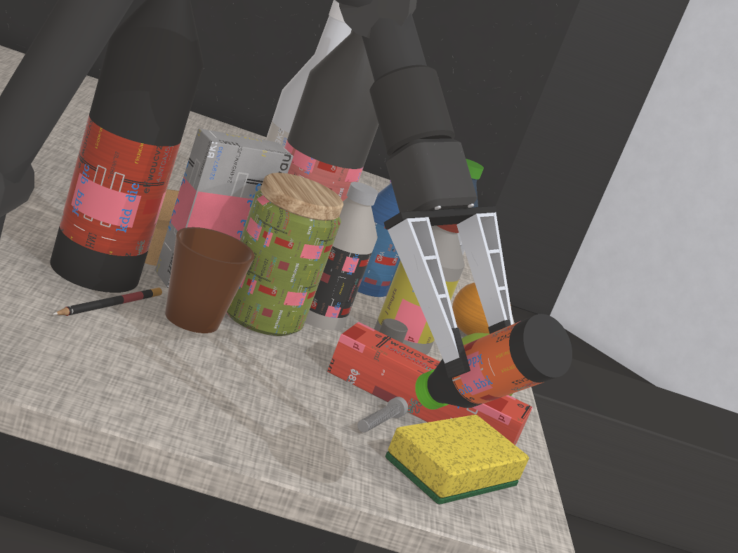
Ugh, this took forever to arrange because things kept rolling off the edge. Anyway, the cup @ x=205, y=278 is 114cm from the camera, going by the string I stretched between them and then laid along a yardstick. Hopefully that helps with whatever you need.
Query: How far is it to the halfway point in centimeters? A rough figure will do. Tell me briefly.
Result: That would be 57cm.
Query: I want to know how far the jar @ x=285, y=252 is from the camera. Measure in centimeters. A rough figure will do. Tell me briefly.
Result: That's 118cm.
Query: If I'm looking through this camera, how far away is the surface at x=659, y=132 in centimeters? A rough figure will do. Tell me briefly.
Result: That's 407cm.
